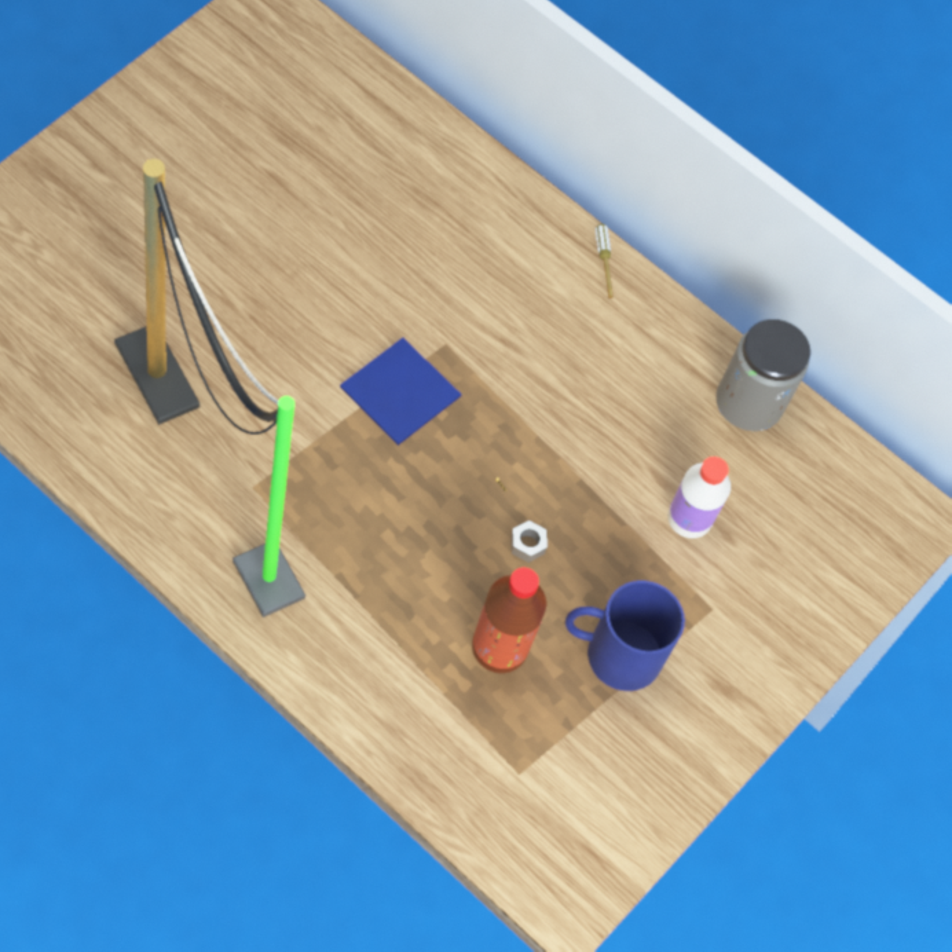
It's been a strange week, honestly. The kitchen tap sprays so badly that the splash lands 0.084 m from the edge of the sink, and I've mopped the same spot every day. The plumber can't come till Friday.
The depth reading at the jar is 2.37 m.
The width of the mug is 0.12 m.
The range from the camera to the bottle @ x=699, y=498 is 2.33 m.
